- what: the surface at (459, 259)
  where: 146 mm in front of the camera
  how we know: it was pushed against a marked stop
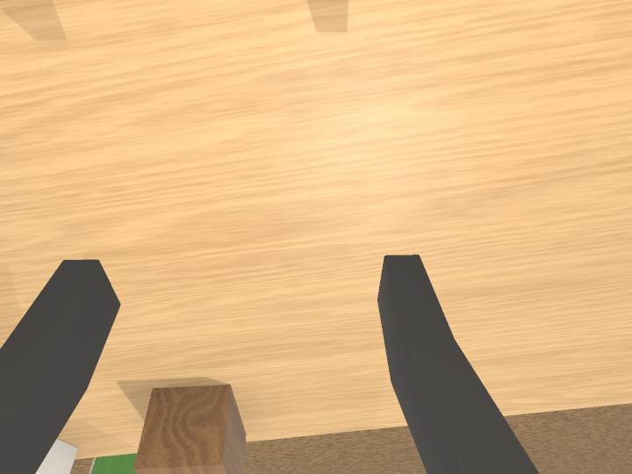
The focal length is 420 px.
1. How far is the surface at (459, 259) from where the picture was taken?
146 mm.
